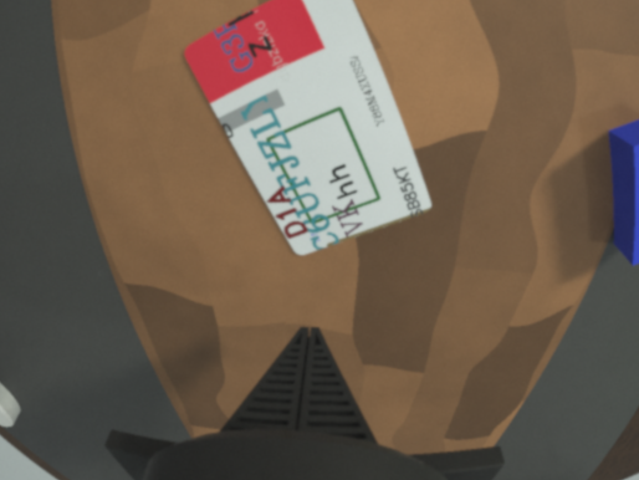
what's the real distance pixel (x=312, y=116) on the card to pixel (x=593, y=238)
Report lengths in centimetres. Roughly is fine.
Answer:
about 13 centimeters
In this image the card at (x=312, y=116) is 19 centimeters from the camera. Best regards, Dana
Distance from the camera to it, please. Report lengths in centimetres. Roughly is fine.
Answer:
19 centimeters
